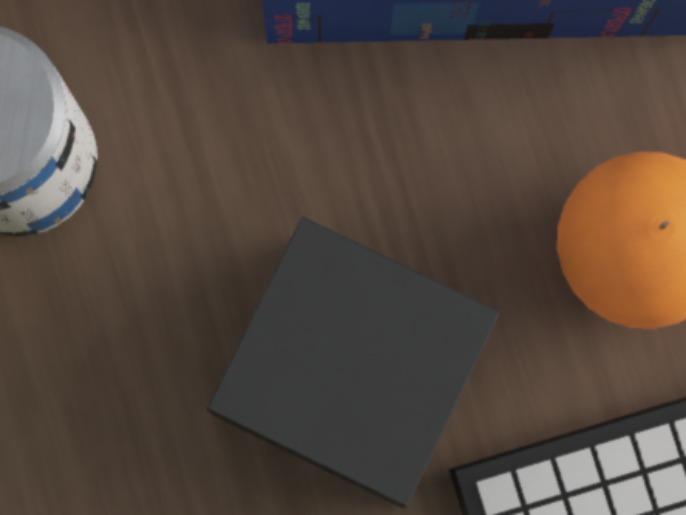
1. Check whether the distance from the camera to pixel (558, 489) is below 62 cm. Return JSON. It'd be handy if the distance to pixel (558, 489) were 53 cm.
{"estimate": false}
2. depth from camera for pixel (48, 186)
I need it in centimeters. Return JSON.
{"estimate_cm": 74.9}
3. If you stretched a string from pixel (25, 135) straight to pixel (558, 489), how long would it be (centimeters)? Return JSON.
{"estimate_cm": 28.7}
